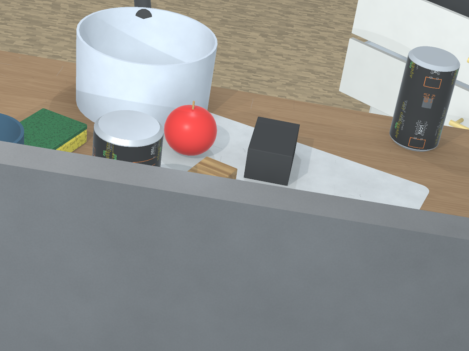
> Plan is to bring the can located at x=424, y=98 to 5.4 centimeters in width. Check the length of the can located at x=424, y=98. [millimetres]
about 134 mm
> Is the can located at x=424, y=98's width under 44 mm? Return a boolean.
false
